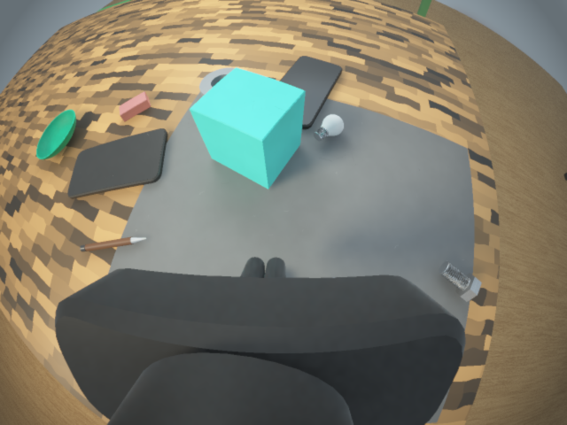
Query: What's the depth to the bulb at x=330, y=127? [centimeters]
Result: 24.5 centimeters, roughly.
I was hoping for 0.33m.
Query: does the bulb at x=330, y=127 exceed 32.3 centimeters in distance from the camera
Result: No.
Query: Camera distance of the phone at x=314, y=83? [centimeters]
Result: I'd say 28.6 centimeters.
